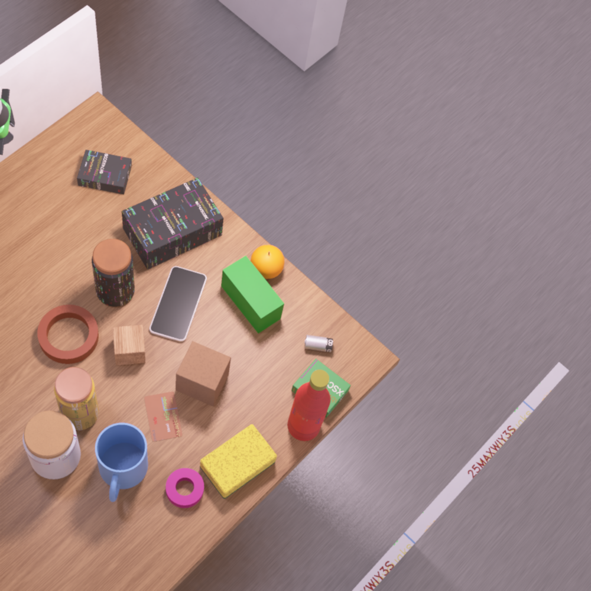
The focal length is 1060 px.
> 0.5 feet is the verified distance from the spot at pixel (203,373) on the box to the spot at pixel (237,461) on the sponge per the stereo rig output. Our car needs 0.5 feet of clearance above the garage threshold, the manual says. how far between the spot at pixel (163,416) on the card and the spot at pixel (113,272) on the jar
Straight line: 0.8 feet.
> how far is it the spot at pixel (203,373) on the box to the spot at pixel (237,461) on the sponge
It's 0.5 feet, as stated.
